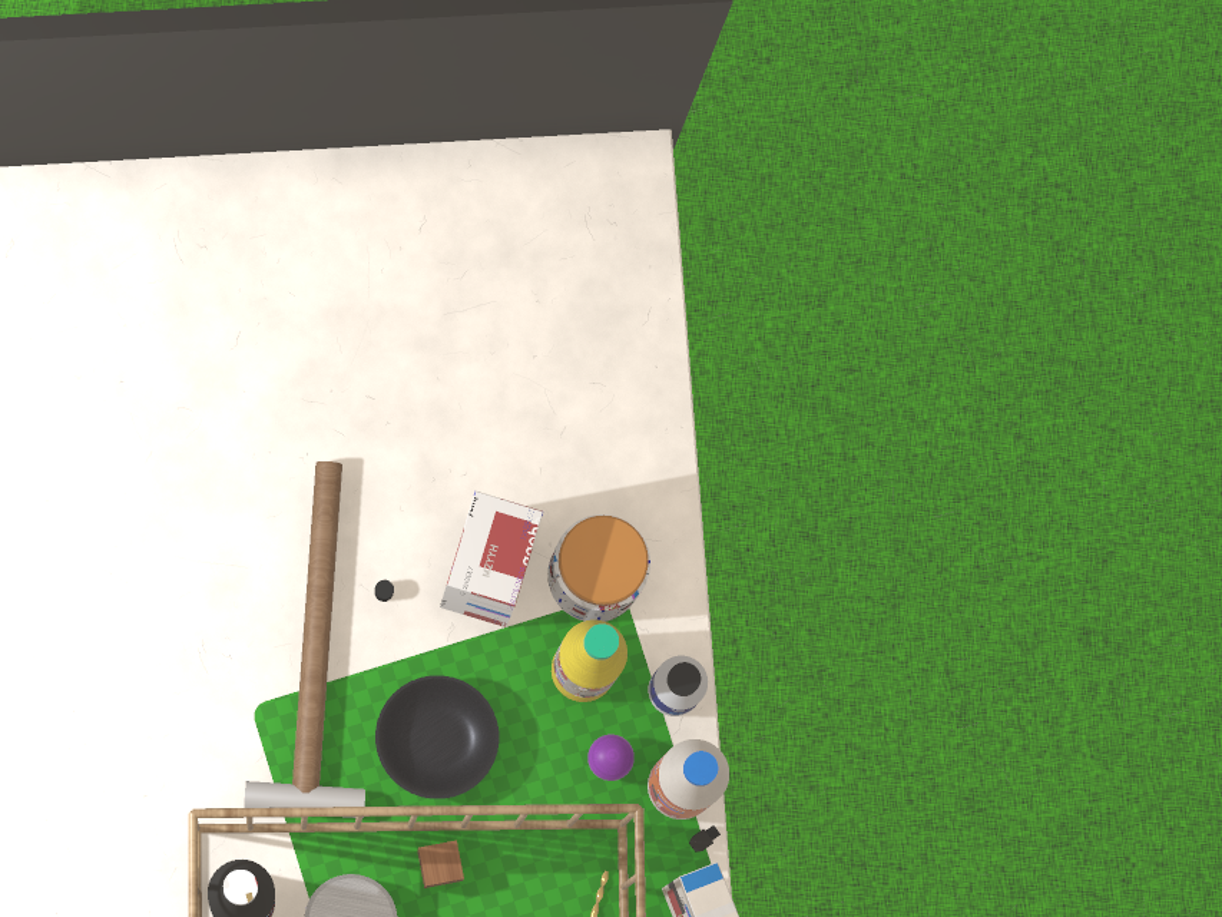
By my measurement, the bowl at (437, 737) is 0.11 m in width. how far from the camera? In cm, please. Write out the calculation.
True size ≈ 11.0 cm (your figure)
Opposite edges: (376, 737), (497, 737)
Size in pixels = 497 - 376 = 121 px
Focal length ≈ 4260 px
Distance from the camera = focal length · true size / size in pixels = 4260 · 11.0 / 121 = 387.3 cm
